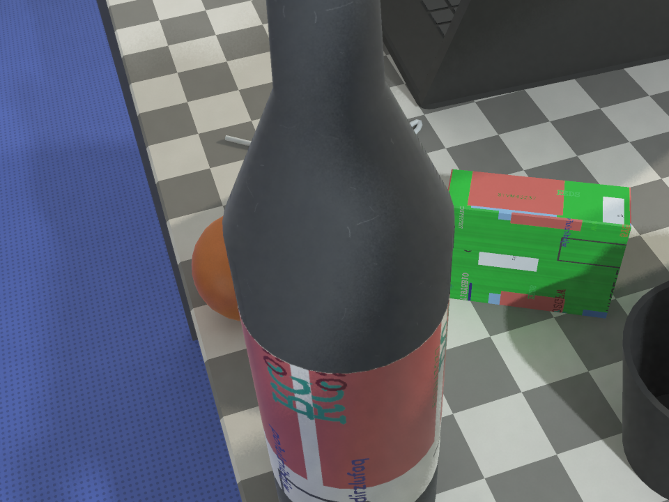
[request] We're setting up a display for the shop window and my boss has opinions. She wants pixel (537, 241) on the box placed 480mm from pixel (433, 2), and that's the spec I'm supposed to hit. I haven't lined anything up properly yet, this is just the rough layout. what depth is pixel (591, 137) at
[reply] 588mm or so.
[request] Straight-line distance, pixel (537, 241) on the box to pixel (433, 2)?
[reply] Roughly 303mm.
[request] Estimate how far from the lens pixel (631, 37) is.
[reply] 584mm from the camera.
